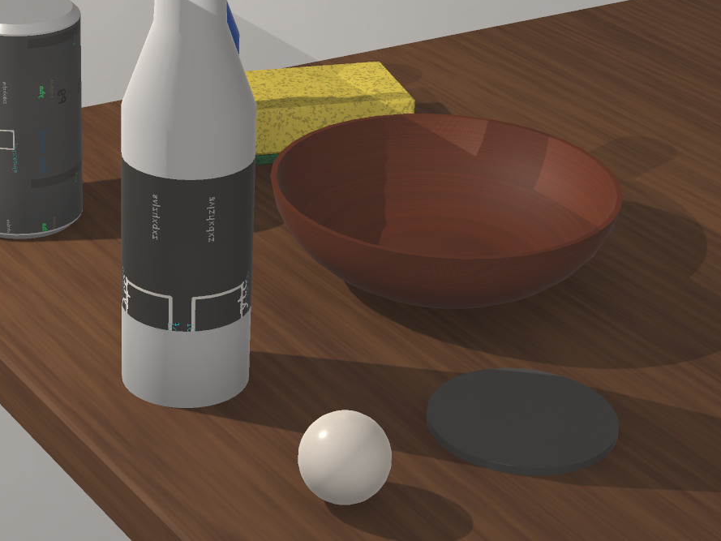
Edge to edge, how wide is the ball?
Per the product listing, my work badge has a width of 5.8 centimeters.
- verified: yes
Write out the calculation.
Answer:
Depth: about 81.4 cm
Edge pixels: (298, 457), (391, 457)
Apparent size = 391 - 298 = 93 px
Focal length: about 1940 px
True size = depth * apparent size / focal length = 81.4 * 93 / 1940 = 3.9 cm
